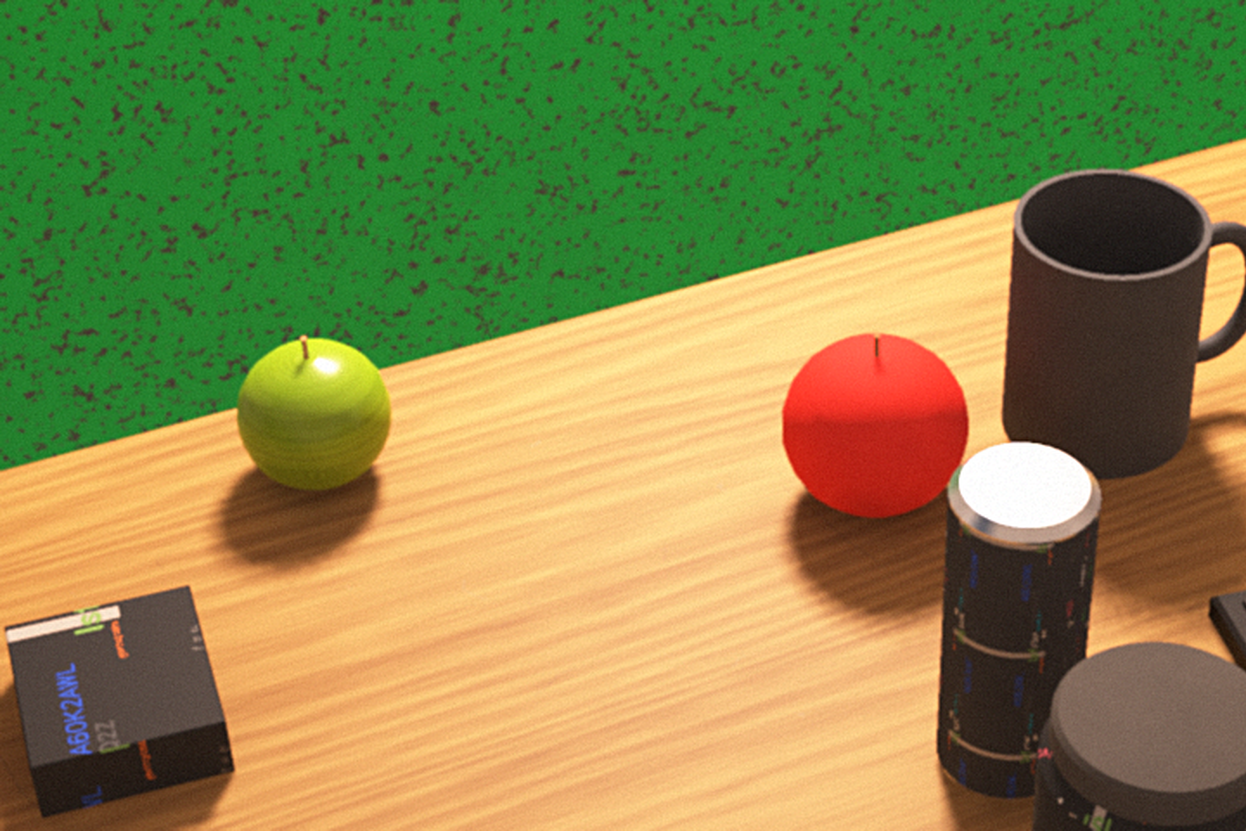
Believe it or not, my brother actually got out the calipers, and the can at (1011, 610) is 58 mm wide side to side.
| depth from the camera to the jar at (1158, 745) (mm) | 920 |
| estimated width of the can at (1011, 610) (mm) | 58 |
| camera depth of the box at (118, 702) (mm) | 1103 |
